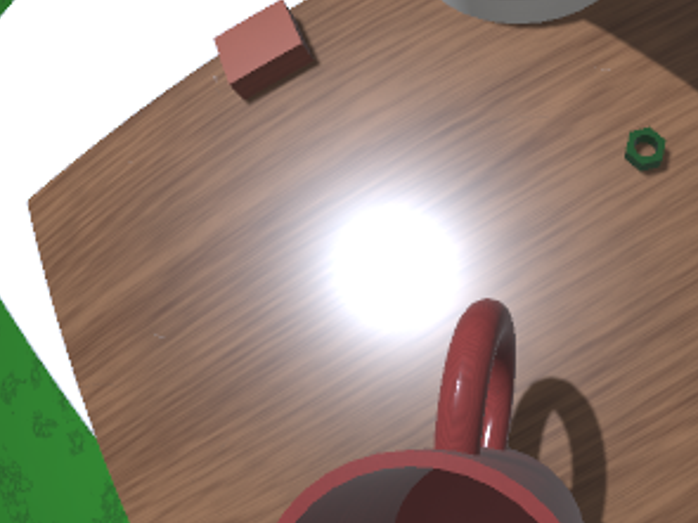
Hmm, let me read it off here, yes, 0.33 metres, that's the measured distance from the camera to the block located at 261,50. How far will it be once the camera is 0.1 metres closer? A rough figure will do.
Going by the figure you gave, it's 0.23 metres.
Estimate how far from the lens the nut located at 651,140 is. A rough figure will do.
In camera coordinates, the nut located at 651,140 has a depth of 0.27 metres.
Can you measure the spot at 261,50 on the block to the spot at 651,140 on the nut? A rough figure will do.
In the real scene, the spot at 261,50 on the block and the spot at 651,140 on the nut are separated by 0.19 metres, point to point.
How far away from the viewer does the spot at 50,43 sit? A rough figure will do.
The camera is separated from the spot at 50,43 by 0.42 metres.
